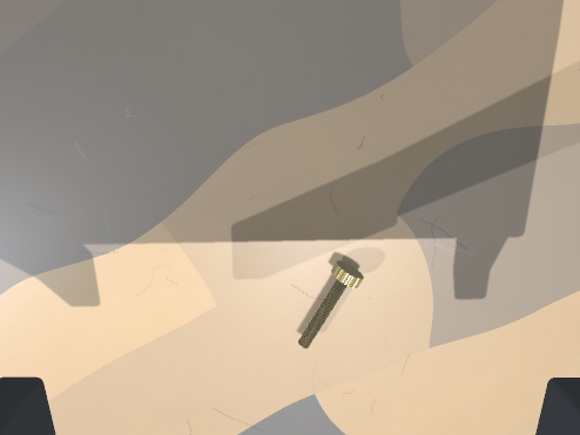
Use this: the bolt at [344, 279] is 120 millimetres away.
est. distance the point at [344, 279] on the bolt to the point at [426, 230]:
31 millimetres
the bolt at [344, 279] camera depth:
120 millimetres
